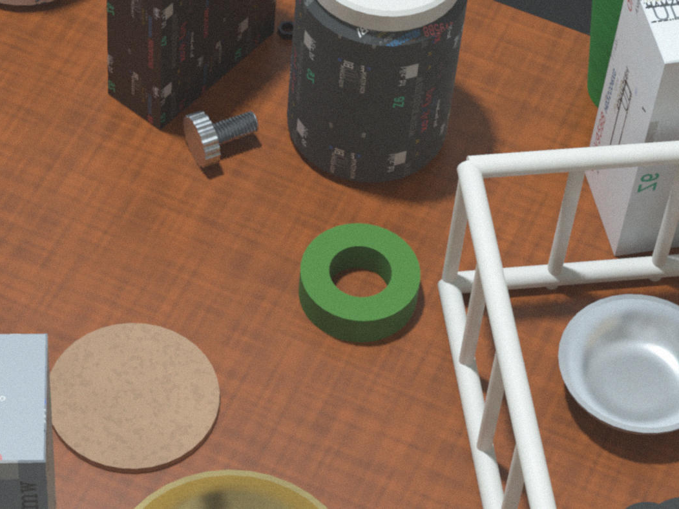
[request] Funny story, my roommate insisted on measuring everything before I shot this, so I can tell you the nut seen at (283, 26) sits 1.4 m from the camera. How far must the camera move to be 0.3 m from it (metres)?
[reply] 1.1 m.
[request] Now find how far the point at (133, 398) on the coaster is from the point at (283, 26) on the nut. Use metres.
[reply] 0.26 m.
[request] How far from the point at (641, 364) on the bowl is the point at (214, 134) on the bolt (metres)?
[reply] 0.26 m.
